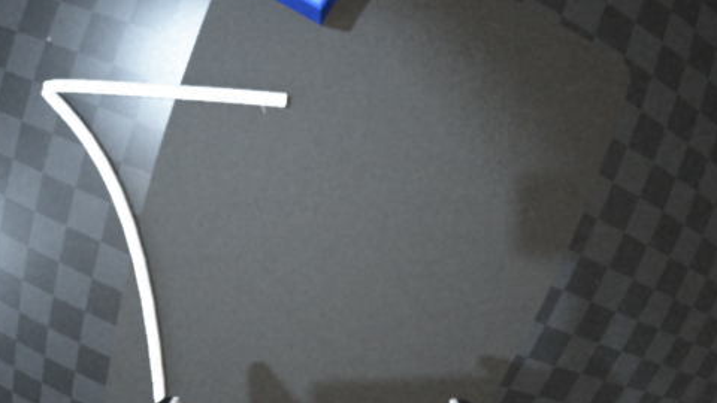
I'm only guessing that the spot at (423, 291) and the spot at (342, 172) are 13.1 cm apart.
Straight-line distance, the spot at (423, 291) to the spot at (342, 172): 7.3 cm.
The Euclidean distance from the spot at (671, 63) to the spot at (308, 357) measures 26 cm.
